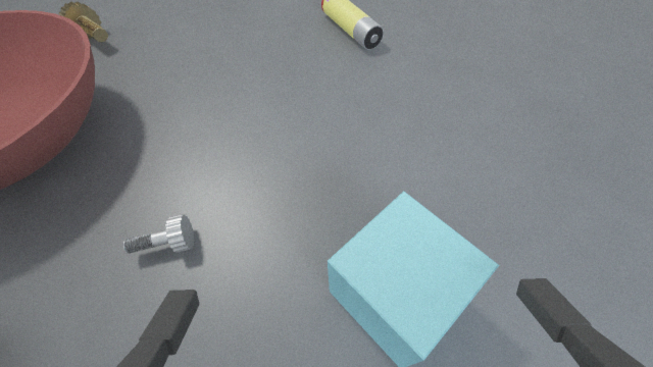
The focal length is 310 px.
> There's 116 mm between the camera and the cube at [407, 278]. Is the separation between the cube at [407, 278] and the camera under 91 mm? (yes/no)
No.
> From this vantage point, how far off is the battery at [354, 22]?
262 mm.
